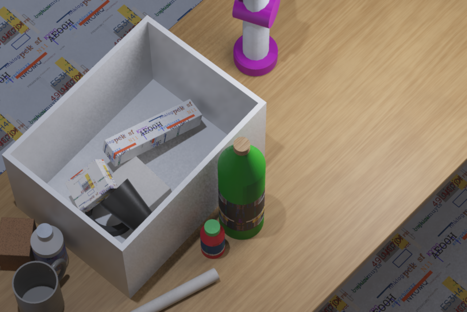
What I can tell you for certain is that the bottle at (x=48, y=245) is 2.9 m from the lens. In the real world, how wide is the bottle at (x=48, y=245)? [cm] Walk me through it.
Distance from the camera = 290.0 cm (given)
Endpoints: (32, 250), (64, 242)
Size in pixels = sqrt((64 - 32)^2 + (250 - 242)^2) = 33 px
Focal length ≈ 1550 px
Physical size = distance from the camera * size in pixels / focal length = 290.0 * 33 / 1550 = 6.2 cm
